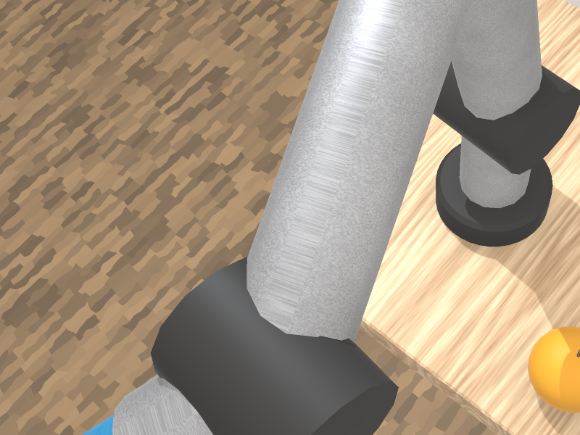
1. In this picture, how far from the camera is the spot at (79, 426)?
about 154.1 cm
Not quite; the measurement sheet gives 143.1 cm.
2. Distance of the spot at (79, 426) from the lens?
143.1 cm
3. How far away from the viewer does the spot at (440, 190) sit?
about 64 cm
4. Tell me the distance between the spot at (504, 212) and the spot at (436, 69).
about 32.4 cm
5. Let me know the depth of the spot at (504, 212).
about 62 cm
